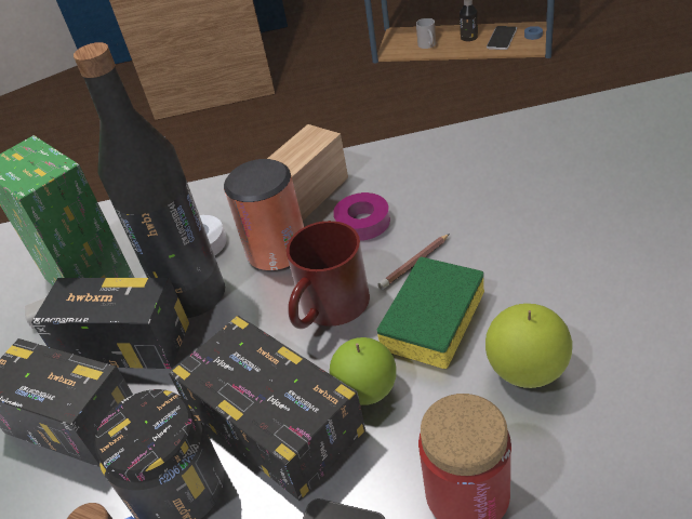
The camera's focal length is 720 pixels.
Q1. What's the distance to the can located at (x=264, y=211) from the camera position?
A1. around 30 inches

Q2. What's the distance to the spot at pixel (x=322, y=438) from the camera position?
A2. around 23.7 inches

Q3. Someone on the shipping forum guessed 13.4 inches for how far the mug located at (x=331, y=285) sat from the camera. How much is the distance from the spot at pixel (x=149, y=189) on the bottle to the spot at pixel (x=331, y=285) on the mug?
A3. around 7.7 inches

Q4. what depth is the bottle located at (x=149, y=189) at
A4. around 26.6 inches

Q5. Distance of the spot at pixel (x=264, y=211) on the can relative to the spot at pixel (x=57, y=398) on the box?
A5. around 10.7 inches

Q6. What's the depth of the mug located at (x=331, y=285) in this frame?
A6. around 28.1 inches

